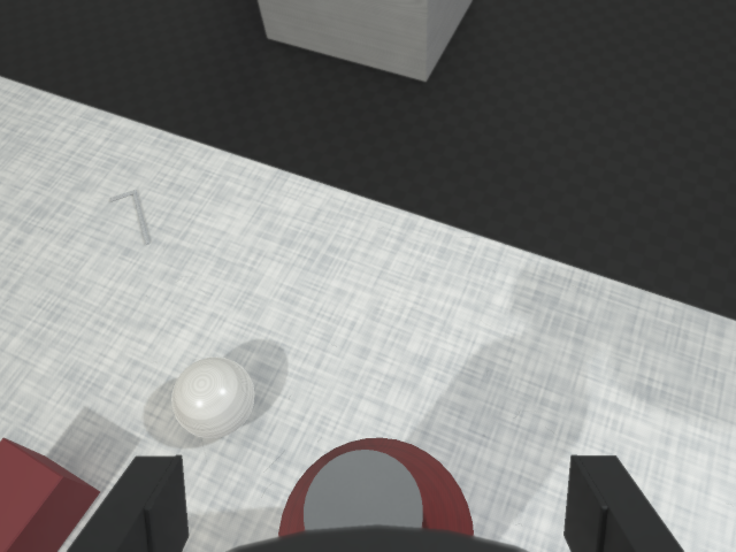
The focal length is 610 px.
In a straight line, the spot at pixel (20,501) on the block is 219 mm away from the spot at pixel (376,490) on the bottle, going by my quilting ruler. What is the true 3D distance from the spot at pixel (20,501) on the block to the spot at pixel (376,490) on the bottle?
219 mm.

